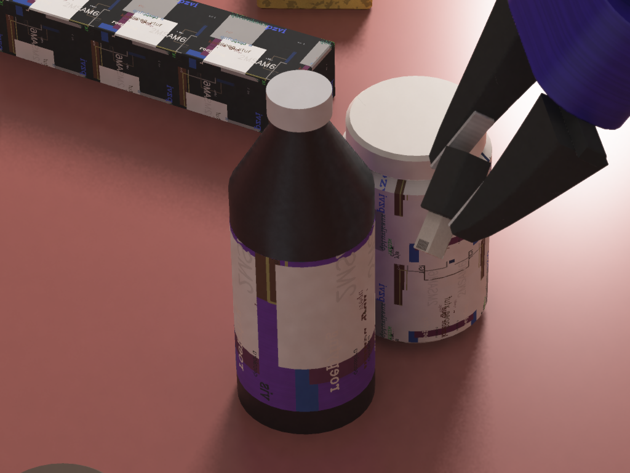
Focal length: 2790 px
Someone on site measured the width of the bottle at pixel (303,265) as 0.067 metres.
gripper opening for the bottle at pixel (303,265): 0.067 metres
